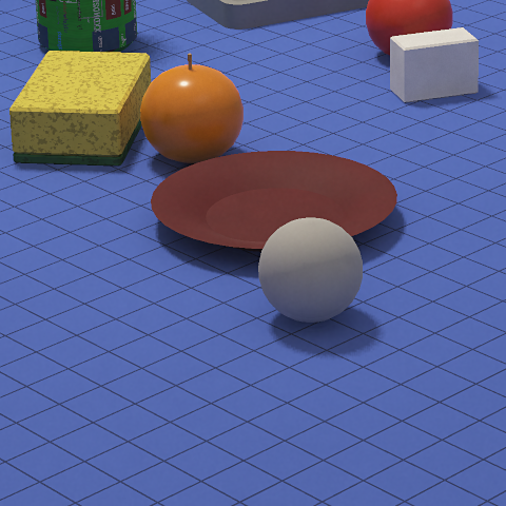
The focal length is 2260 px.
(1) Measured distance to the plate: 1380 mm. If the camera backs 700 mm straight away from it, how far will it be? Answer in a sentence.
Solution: That would be 2080 mm.
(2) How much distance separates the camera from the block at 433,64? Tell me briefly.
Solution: 1525 mm from the camera.
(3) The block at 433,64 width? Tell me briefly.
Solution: 60 mm
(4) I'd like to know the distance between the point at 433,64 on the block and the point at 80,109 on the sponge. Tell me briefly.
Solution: Straight line: 251 mm.
